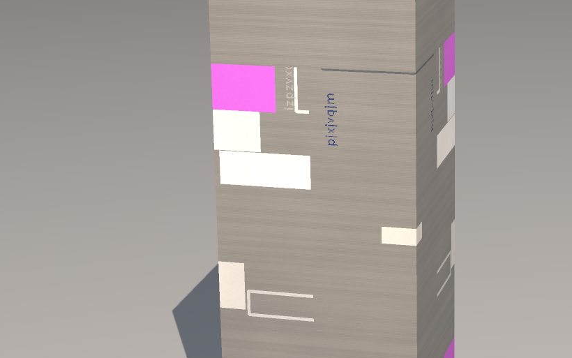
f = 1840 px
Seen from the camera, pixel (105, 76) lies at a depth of 139 centimeters.
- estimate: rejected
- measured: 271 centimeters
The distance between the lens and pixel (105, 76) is 271 centimeters.
